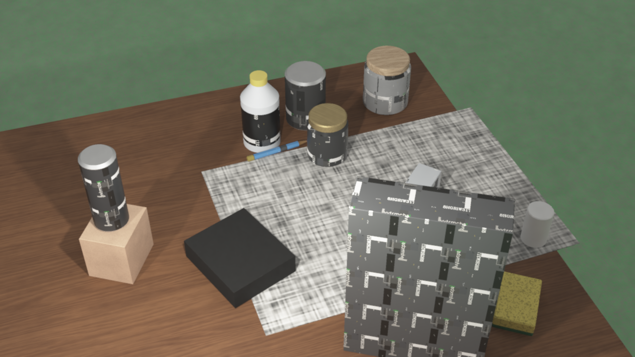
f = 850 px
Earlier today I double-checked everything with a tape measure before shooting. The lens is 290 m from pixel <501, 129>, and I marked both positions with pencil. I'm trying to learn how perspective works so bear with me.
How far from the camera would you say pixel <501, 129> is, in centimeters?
Roughly 290.8 cm. The 290 m figure must have the wrong number or unit.

